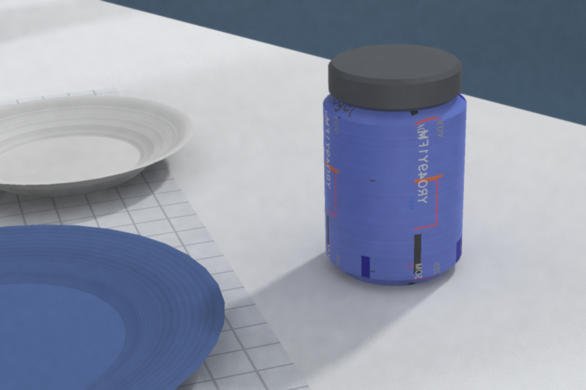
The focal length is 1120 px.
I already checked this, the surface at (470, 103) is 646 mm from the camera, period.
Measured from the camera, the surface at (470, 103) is 646 mm away.
